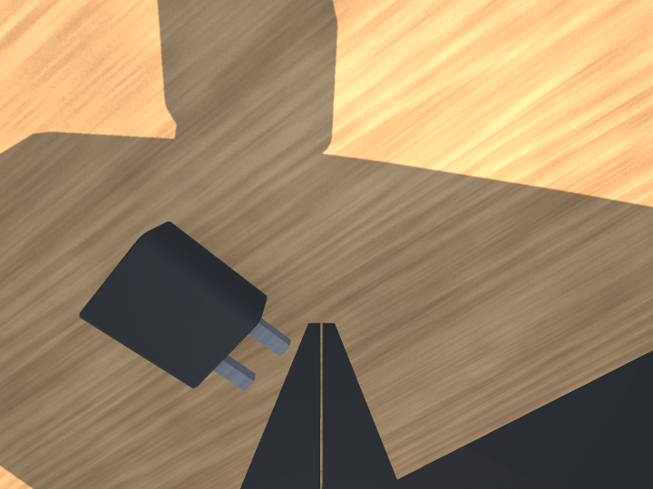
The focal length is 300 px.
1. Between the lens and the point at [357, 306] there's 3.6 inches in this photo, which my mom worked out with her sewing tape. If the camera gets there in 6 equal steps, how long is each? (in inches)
0.6
